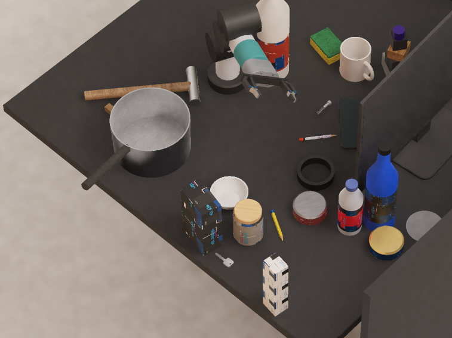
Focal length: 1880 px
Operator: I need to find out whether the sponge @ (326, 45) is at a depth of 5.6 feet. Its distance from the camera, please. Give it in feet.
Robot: about 16.1 feet
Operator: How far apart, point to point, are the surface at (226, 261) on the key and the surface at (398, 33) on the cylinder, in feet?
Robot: about 2.4 feet
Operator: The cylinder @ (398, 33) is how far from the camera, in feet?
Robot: about 15.6 feet
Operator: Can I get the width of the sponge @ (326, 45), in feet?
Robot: about 0.2 feet
